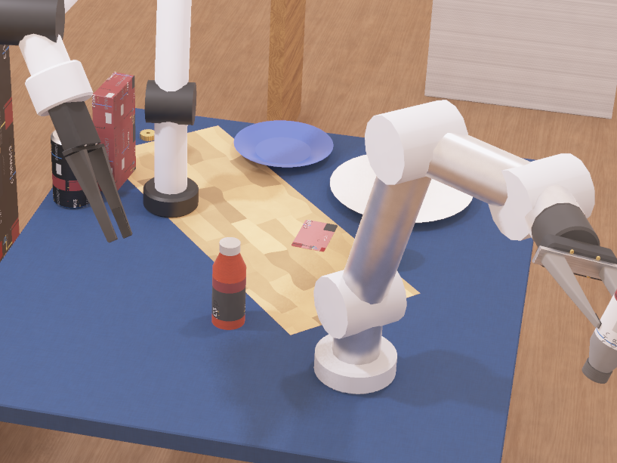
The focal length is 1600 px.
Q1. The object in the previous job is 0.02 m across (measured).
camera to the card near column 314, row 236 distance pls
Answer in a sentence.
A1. Along the camera's viewing axis, the card near column 314, row 236 is 2.53 m out.

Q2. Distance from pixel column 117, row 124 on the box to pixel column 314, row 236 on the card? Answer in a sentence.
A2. Taking depth into account, pixel column 314, row 236 on the card and pixel column 117, row 124 on the box are 0.37 m apart.

